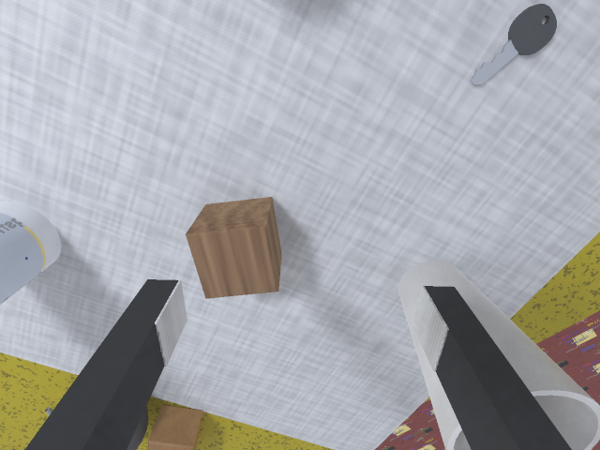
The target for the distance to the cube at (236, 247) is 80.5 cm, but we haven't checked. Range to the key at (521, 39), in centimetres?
It's 16.2 cm away.
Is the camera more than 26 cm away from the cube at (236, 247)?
No.
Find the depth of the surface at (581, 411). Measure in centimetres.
Estimated at 14 cm.
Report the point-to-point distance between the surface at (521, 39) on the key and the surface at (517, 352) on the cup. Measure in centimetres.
I'd say 15.4 cm.
